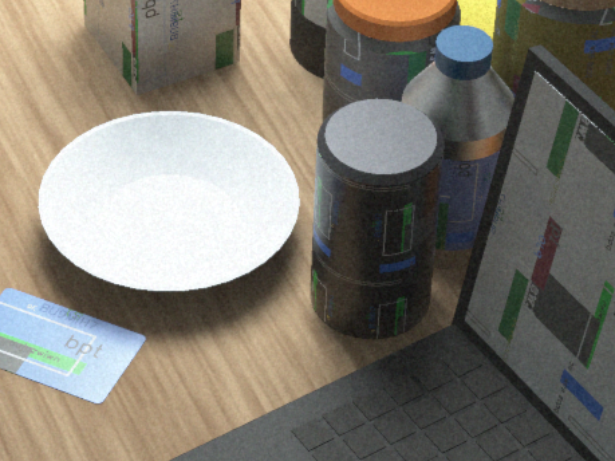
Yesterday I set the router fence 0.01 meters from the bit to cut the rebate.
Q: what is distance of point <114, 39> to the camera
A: 1.52 meters
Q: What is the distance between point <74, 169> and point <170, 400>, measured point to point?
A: 0.17 meters
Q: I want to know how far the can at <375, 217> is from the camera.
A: 1.31 meters
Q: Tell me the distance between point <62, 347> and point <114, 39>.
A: 0.23 meters
